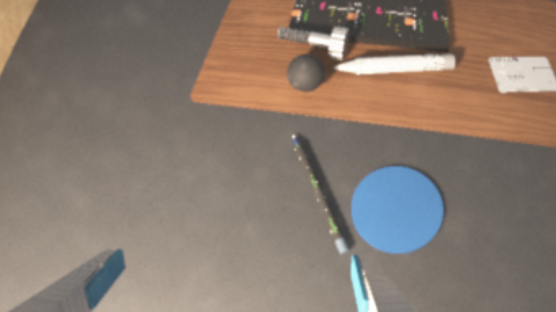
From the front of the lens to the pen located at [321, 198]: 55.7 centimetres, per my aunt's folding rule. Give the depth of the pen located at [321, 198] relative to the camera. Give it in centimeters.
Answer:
55.7 centimetres
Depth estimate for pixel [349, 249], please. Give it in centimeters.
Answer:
52.4 centimetres
